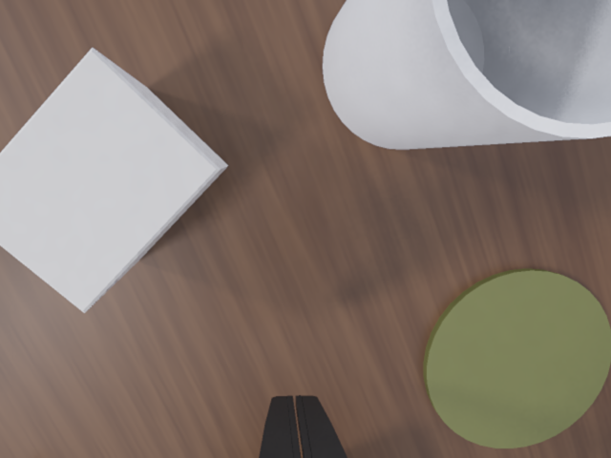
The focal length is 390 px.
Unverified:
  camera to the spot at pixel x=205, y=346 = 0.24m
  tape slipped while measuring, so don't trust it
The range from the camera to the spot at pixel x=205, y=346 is 0.198m.
